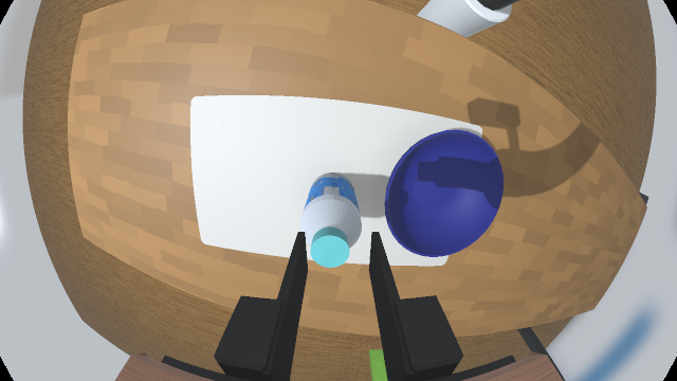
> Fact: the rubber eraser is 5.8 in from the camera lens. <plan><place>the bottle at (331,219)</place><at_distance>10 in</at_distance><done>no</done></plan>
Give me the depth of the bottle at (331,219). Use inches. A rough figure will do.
7 in
